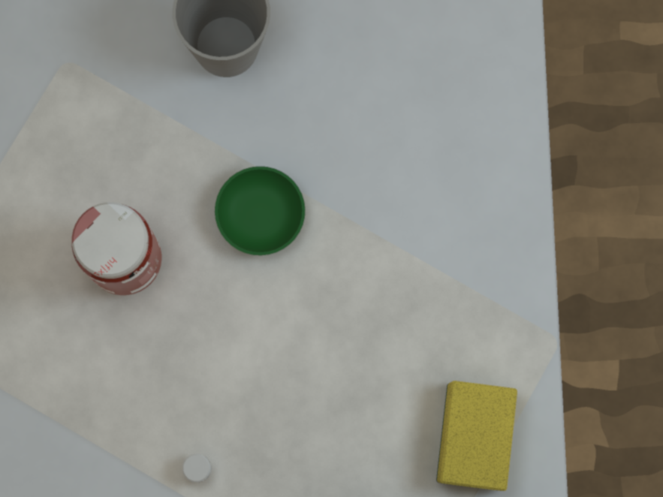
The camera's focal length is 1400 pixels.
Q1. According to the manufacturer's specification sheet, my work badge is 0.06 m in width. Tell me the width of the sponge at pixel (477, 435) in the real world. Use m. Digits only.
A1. 0.06

